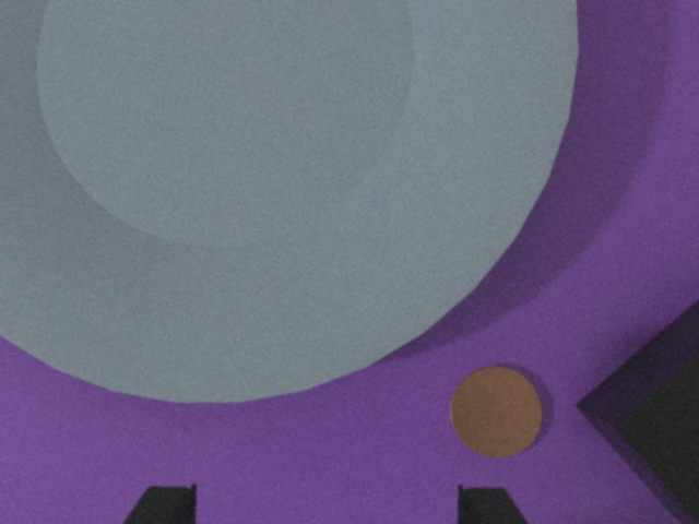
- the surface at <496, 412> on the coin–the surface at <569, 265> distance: 0.044 m
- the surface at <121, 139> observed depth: 0.188 m
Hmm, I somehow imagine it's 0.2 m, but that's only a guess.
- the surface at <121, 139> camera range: 0.188 m
